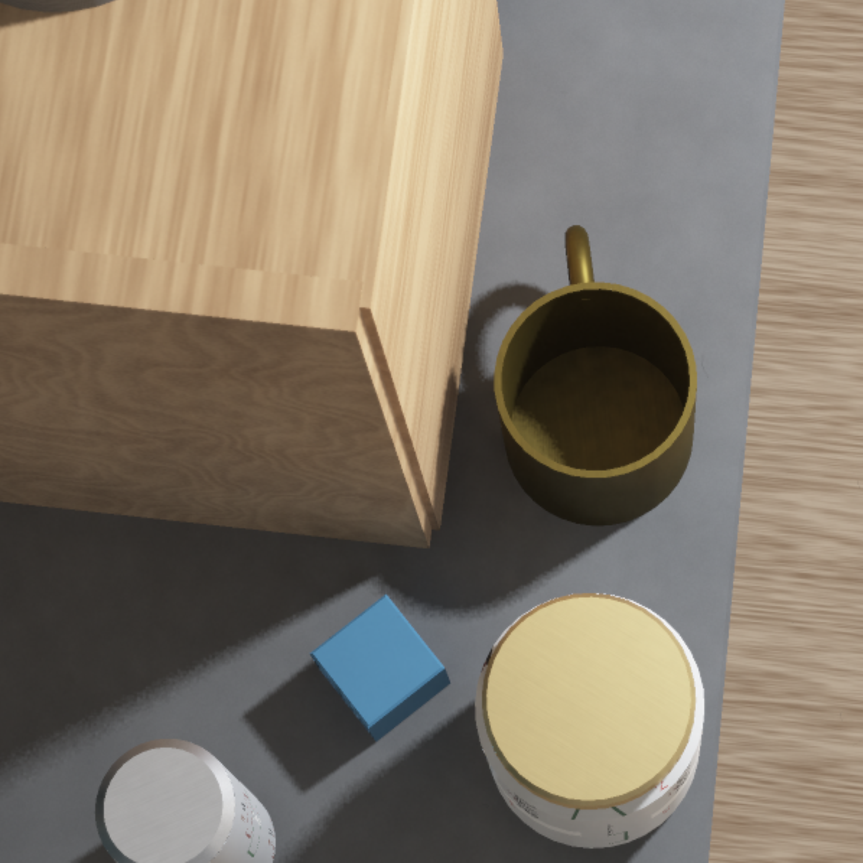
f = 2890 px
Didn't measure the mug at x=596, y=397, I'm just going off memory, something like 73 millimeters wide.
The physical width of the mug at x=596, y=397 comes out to 89 millimeters.
